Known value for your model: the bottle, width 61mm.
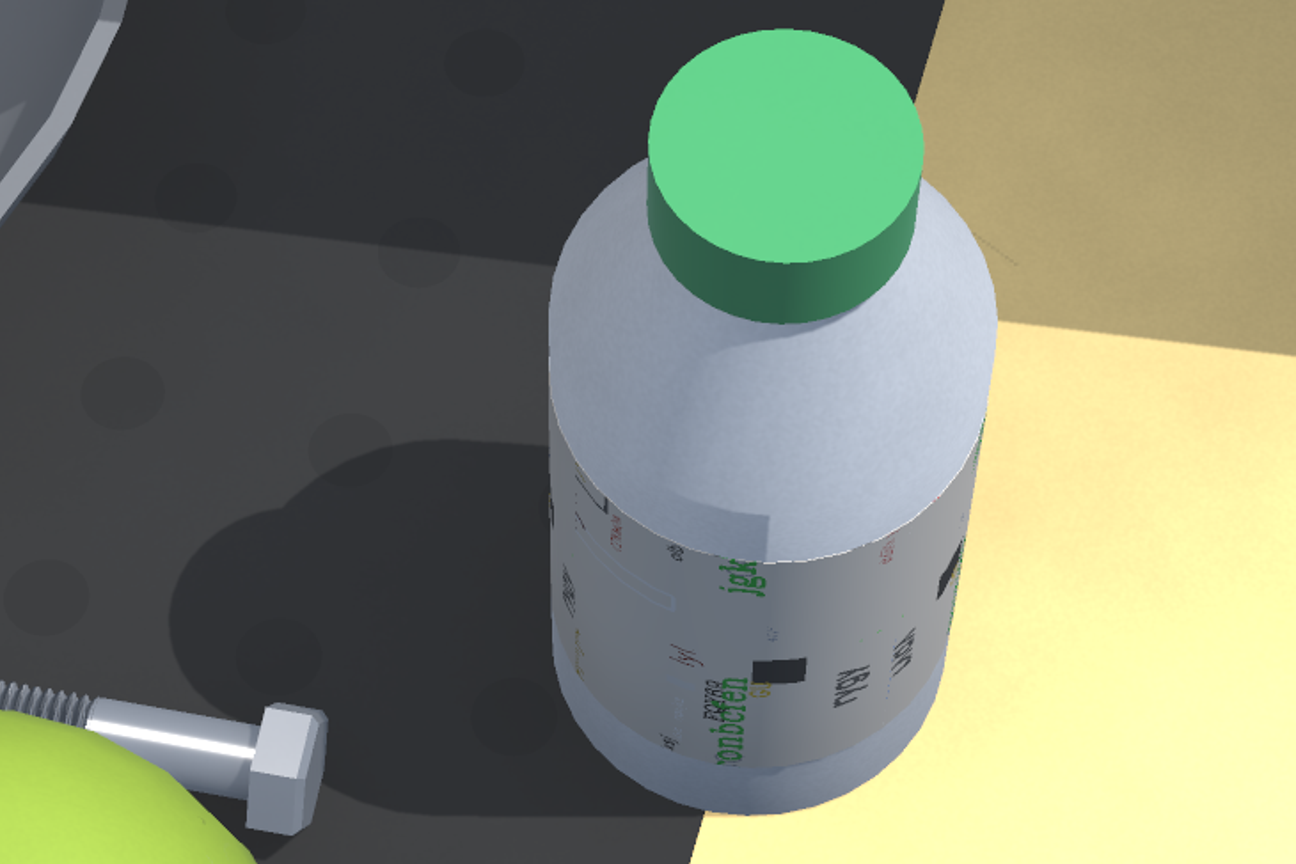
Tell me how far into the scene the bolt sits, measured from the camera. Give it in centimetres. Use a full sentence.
The z-distance from the camera to the bolt is 70.8 cm.

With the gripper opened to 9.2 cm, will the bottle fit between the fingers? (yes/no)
Yes

